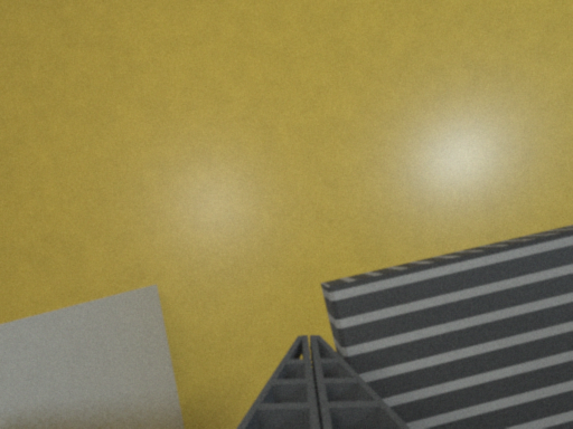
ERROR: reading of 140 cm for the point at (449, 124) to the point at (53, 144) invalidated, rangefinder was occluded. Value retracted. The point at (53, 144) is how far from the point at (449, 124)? 117.3 cm.
